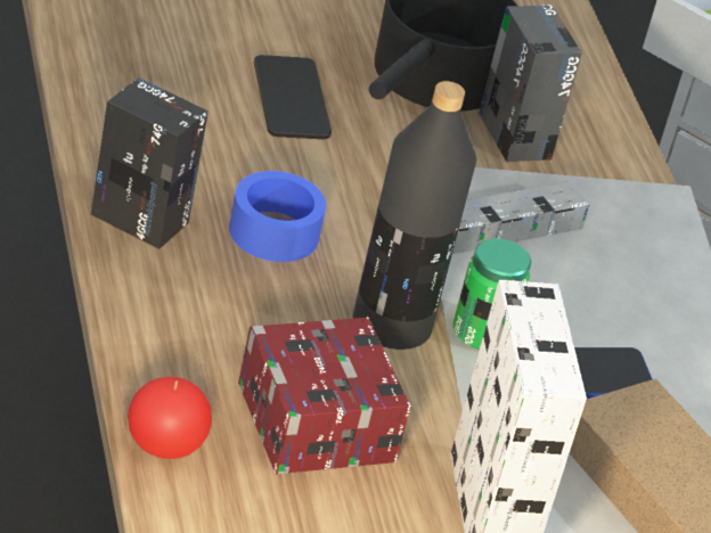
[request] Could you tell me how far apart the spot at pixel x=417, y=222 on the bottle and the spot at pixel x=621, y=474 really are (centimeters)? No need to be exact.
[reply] About 33 centimetres.
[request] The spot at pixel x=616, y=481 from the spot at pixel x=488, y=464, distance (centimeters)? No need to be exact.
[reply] About 19 centimetres.
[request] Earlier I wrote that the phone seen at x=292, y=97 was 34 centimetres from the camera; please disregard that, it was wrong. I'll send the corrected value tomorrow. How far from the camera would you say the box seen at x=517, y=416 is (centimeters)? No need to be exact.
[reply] About 231 centimetres.
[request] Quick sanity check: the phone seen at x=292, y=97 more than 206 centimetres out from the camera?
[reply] Yes.
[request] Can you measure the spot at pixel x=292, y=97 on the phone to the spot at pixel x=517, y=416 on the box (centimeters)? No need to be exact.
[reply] About 79 centimetres.
